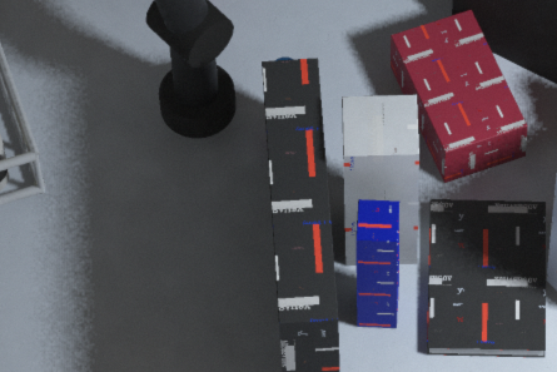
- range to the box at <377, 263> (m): 2.83
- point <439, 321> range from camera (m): 2.93
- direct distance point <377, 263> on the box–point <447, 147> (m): 0.2
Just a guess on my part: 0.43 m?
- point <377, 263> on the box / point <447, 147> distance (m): 0.2
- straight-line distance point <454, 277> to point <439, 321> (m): 0.05
